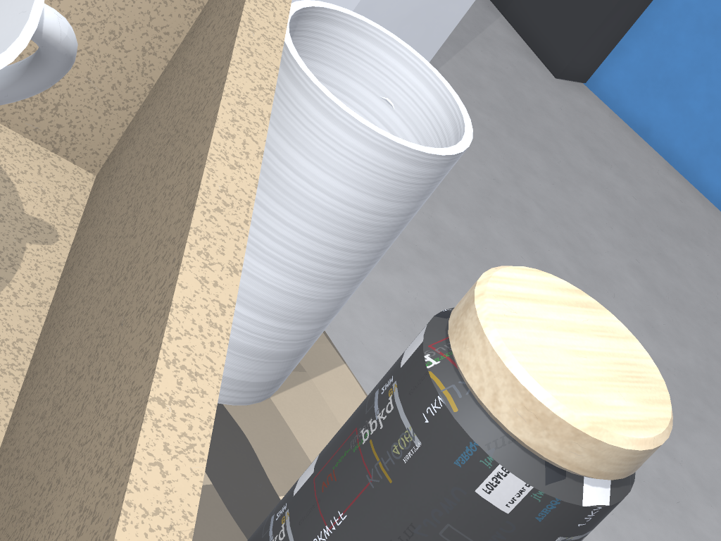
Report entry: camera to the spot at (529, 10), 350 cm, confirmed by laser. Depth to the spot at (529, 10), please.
350 cm
